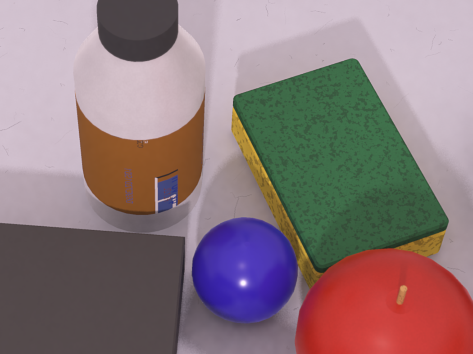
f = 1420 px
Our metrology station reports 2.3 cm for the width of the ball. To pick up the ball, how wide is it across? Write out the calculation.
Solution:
True size = 2.3 cm (from the question)
No estimate is needed, so the answer is 2.3 cm.
